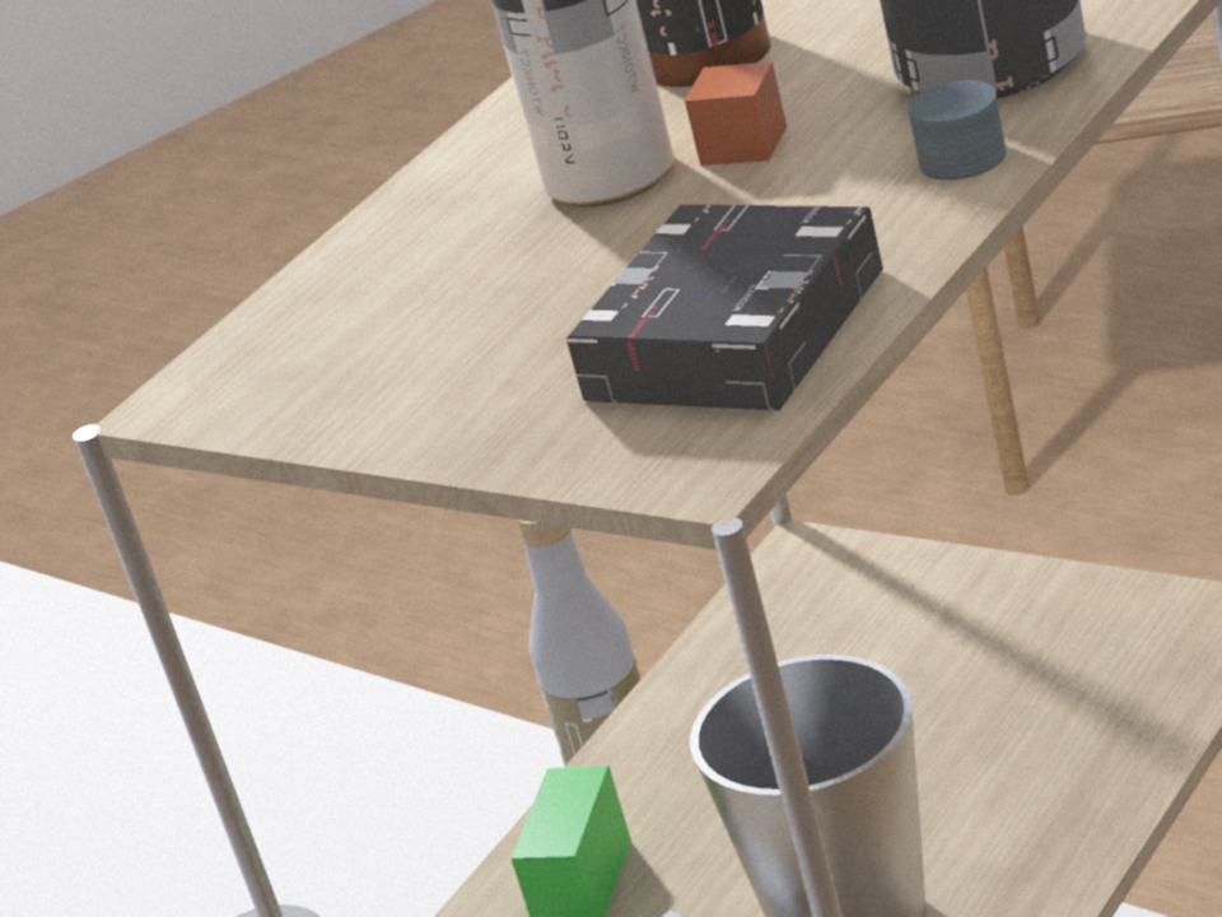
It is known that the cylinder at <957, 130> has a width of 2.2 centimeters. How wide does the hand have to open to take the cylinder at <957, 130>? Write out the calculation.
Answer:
Physical span ≈ 2.2 cm, as given
No estimate is needed, so the answer is 2.2 cm.
